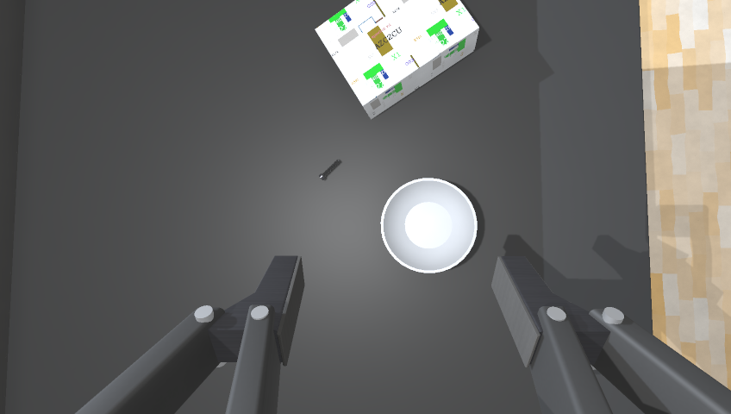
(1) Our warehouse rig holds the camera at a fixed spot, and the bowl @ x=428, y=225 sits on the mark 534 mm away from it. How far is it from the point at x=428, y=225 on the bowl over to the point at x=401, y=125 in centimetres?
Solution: 16.1 centimeters
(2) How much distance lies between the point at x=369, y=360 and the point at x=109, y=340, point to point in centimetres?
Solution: 47.1 centimeters
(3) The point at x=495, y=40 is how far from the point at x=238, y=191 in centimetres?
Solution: 47 centimeters
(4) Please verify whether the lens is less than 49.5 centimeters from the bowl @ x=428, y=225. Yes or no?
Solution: No
